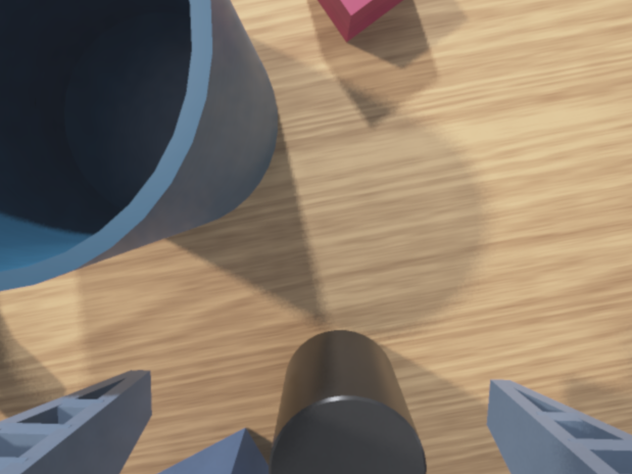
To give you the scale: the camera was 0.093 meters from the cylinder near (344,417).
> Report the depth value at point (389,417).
0.093 meters.
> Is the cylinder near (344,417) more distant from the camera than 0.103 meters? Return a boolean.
False
